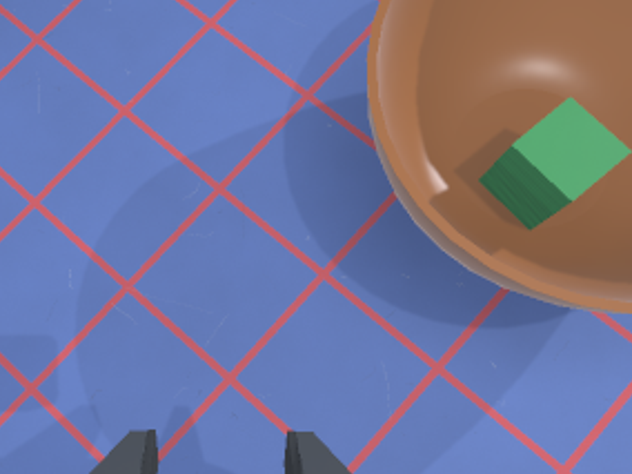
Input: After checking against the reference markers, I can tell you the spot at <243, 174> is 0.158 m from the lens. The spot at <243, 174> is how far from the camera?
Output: 0.158 m
